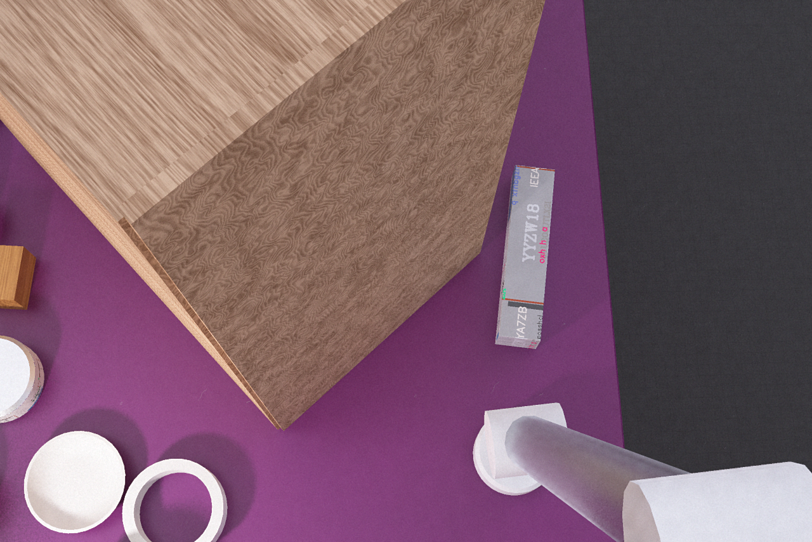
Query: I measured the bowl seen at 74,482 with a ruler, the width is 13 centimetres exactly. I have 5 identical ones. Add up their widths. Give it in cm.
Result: 65 centimetres
